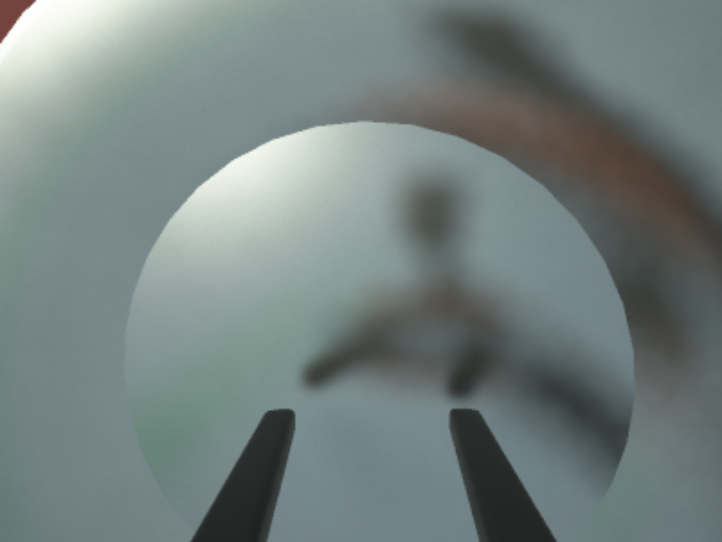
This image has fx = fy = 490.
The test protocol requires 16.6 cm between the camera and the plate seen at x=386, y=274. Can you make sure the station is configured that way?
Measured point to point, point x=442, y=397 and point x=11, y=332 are 11.3 cm apart.
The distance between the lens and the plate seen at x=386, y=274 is 12.3 cm.
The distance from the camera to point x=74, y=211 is 12.5 cm.
